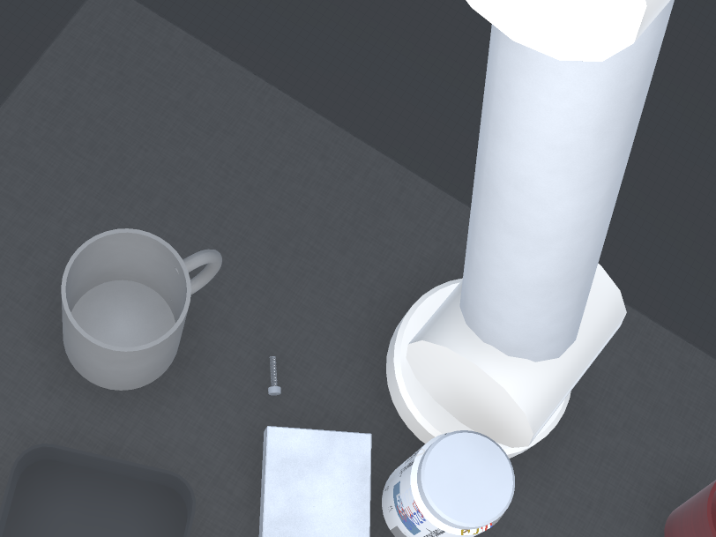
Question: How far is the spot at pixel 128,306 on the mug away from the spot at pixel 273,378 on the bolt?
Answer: Roughly 12.4 centimeters.

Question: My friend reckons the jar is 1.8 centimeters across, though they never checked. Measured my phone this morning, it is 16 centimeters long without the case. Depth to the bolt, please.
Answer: The bolt sits about 100.5 centimeters away.

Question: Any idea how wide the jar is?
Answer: Around 6.9 centimeters across.

